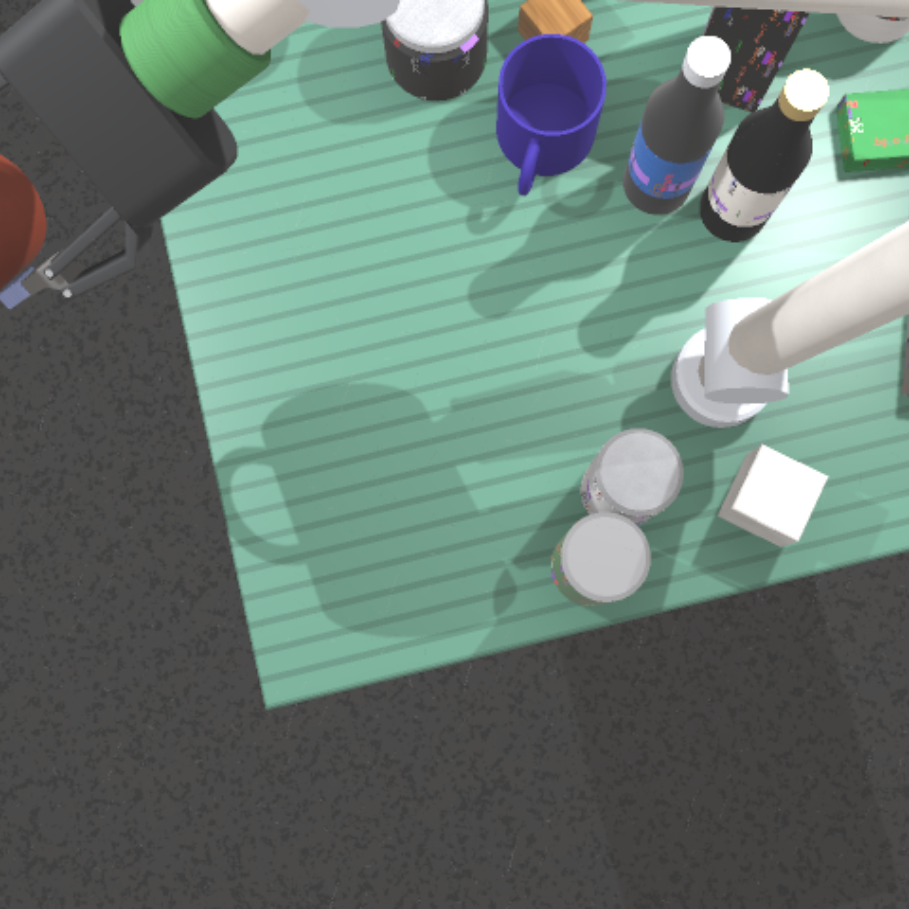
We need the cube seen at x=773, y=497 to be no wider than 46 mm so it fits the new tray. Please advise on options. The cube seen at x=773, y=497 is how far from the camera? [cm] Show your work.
Real span ≈ 6.5 cm
Edges: (735, 477), (809, 514)
Span in the image = sqrt((809 - 735)^2 + (514 - 477)^2) = 83 px
Focal length ≈ 1210 px
Depth = focal length * real span / span in the image = 1210 * 6.5 / 83 = 94.8 cm
